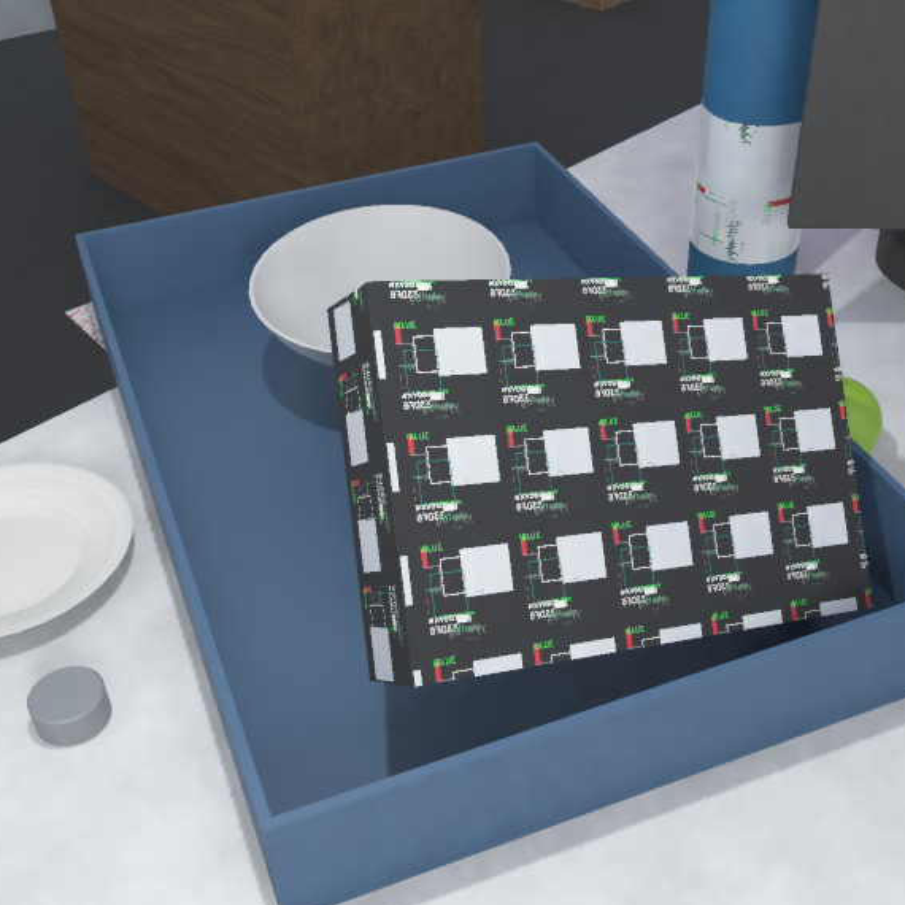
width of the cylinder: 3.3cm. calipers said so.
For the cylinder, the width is 3.3cm.
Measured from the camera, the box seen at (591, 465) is 50.5cm away.
